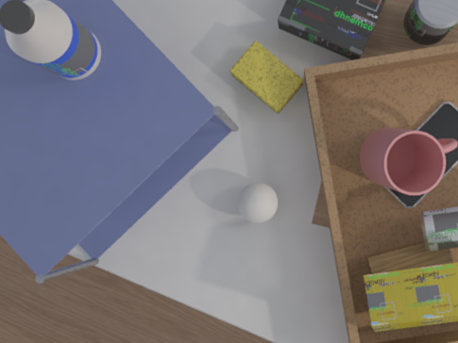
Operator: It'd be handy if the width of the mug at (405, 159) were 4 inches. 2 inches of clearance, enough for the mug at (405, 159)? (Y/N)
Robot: N
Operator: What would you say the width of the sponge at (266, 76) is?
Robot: 2 inches
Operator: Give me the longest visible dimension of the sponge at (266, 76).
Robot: 4 inches
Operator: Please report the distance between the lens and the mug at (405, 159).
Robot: 43 inches
